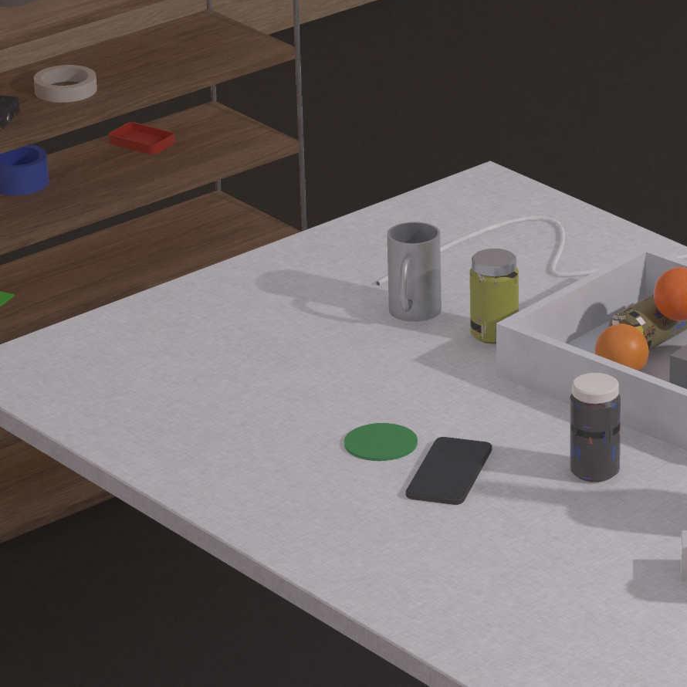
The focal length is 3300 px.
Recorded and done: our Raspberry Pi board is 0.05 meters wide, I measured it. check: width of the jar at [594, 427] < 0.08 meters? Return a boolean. True
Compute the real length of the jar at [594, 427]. 0.13 meters.
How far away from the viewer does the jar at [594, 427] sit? 3.92 meters.
